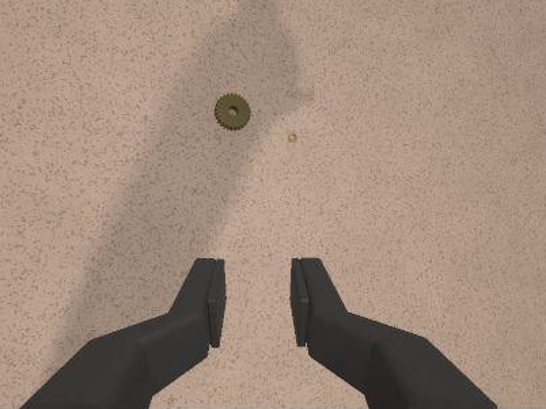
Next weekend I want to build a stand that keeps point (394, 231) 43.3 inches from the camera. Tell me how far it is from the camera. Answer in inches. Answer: 13.9
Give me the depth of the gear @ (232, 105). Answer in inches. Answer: 11.5
